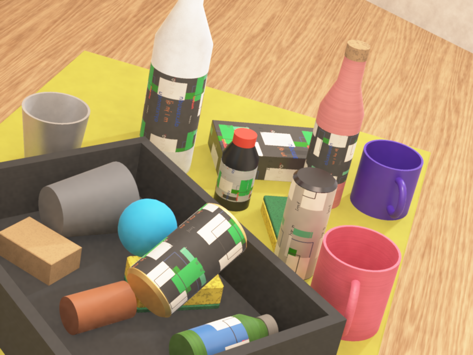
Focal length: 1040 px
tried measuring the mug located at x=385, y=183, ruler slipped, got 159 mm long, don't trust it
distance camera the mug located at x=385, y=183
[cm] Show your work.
Actual size ≈ 11.5 cm
Opposite edges: (374, 218), (397, 142)
Apparent size = √((397 - 374)² + (218 - 142)²) = 79 px
Depth = focal length · actual size / apparent size = 1040 · 11.5 / 79 = 151.4 cm
